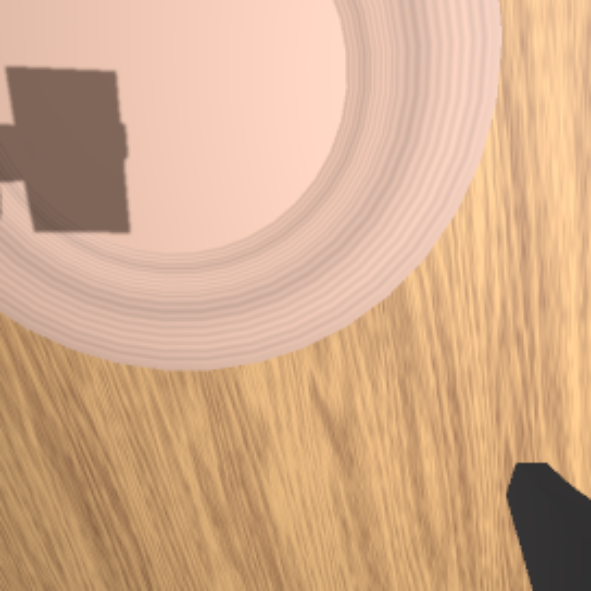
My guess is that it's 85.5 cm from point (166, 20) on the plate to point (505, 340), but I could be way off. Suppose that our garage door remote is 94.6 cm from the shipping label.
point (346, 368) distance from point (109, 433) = 12.3 cm
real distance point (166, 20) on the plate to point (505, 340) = 19.2 cm
